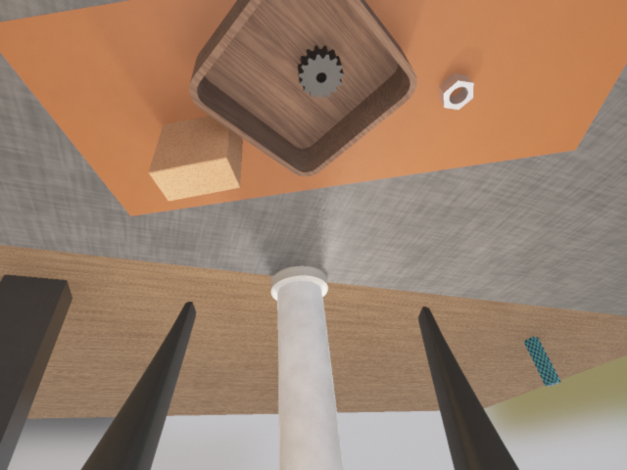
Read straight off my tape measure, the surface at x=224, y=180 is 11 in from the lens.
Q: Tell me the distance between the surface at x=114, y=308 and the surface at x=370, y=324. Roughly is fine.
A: 62 in
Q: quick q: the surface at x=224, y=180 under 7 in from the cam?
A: No
